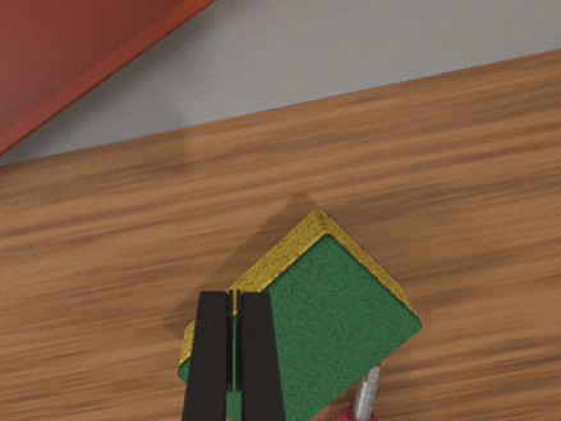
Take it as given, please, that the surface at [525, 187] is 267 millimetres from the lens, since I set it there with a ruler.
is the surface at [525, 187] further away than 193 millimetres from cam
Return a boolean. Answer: True
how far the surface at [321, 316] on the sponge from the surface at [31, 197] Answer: 147 millimetres.
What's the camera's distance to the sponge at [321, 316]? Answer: 240 millimetres.
